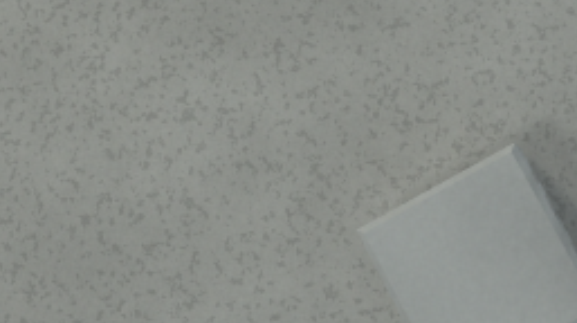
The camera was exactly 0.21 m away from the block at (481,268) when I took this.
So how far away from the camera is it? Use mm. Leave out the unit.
210
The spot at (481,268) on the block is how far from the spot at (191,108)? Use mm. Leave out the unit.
81
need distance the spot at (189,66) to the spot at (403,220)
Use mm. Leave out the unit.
69
